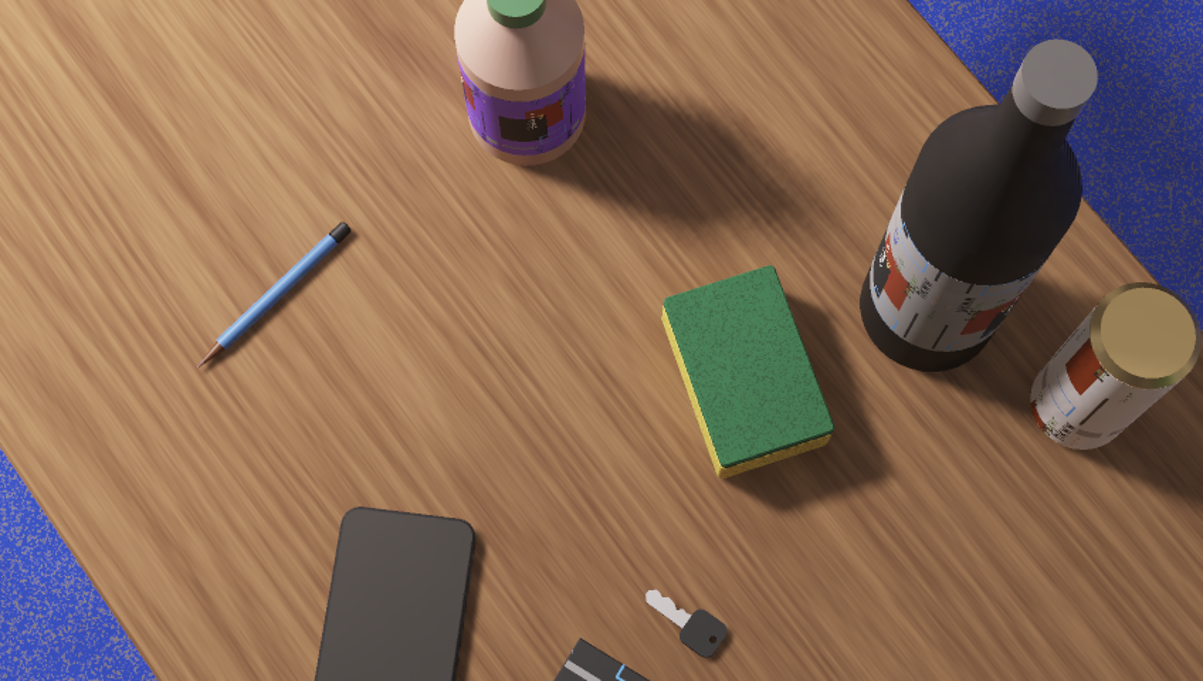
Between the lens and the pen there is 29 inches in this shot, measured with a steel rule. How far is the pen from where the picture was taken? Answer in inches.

29 inches

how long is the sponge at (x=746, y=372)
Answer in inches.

approx. 2.9 inches

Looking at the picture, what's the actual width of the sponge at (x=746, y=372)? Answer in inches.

approx. 1.9 inches

